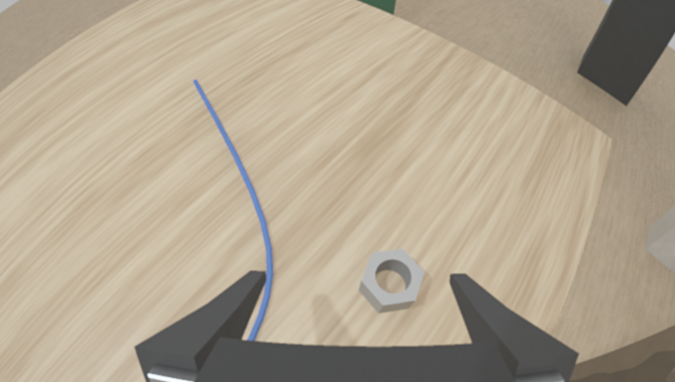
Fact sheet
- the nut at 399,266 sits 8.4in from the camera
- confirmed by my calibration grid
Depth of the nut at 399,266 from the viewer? 8.4in.
